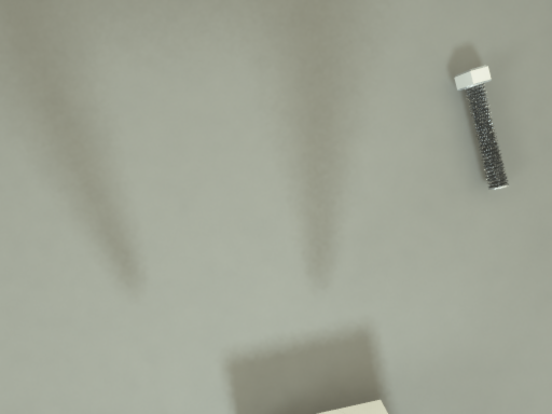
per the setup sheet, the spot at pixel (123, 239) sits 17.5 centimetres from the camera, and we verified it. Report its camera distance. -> 17.5 centimetres
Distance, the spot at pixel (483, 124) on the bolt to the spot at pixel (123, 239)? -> about 15.5 centimetres
